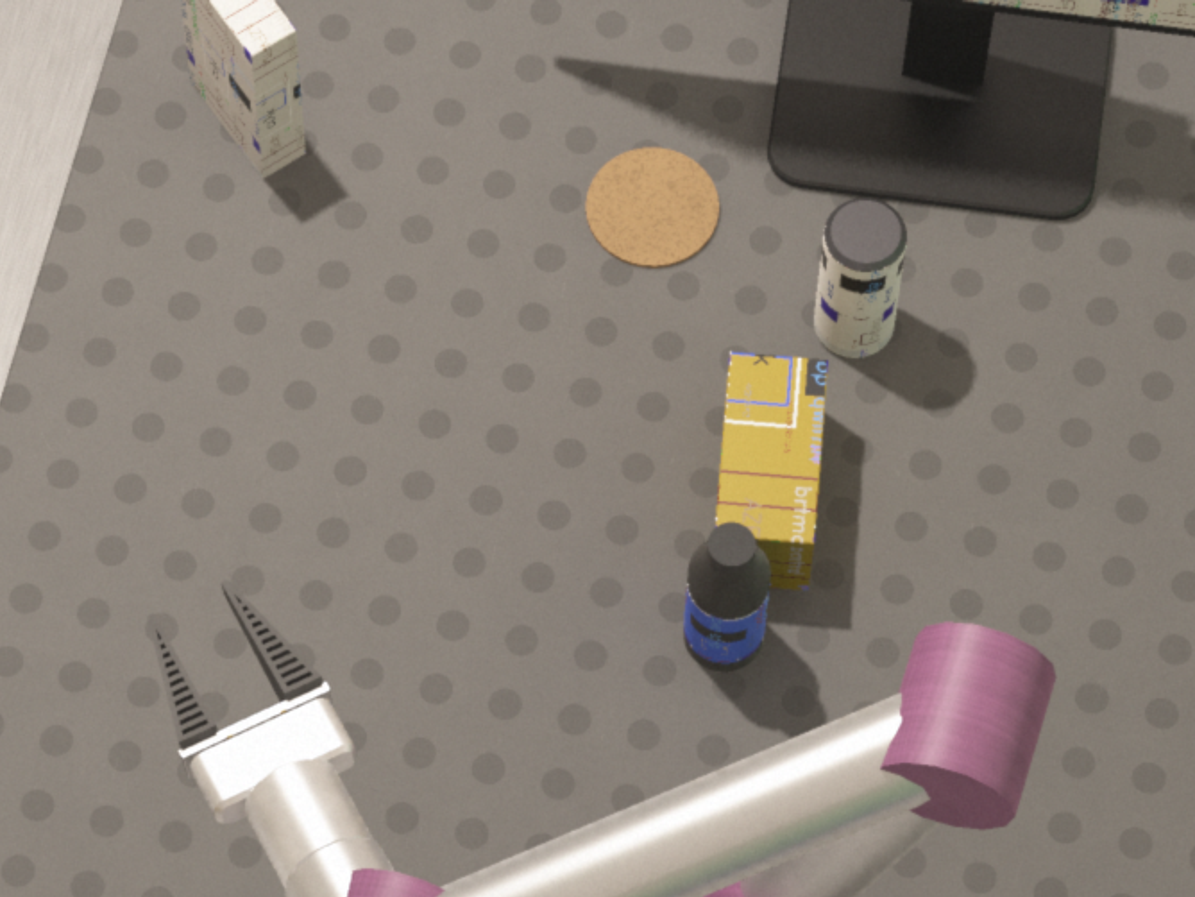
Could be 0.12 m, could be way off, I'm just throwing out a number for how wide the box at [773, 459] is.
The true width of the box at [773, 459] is 0.06 m.
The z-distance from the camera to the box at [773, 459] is 3.38 m.
